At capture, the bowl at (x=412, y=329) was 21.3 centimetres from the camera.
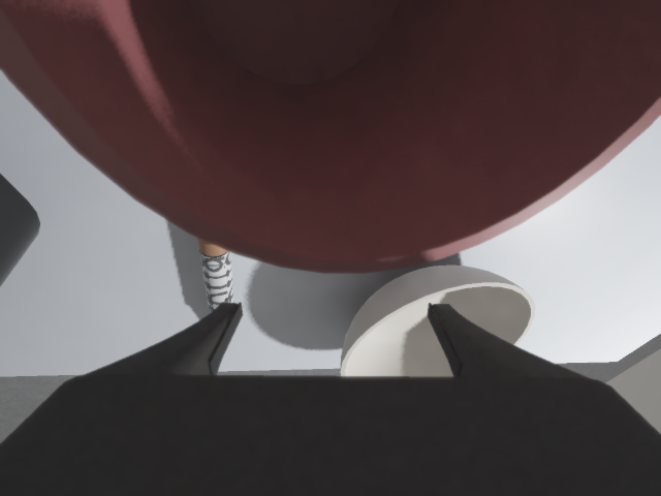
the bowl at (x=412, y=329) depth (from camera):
21.3 centimetres
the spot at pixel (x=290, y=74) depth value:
9.9 centimetres
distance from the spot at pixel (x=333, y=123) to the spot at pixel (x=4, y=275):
11 centimetres
